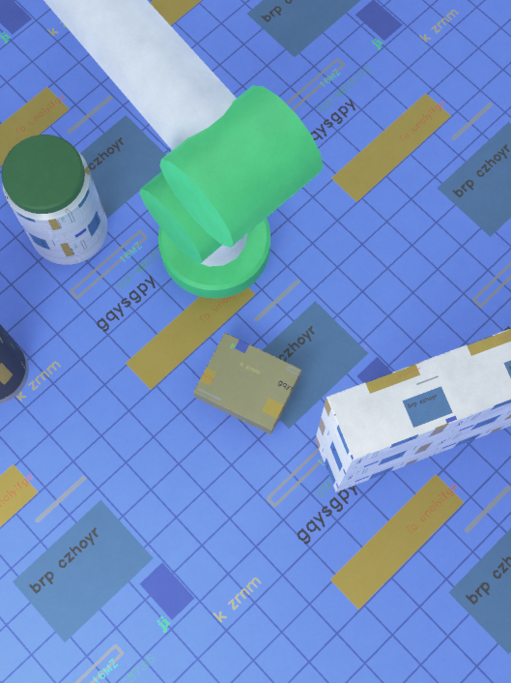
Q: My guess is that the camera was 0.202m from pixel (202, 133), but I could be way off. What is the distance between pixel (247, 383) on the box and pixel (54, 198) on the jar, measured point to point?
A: 0.263m
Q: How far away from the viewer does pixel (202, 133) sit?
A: 0.827m
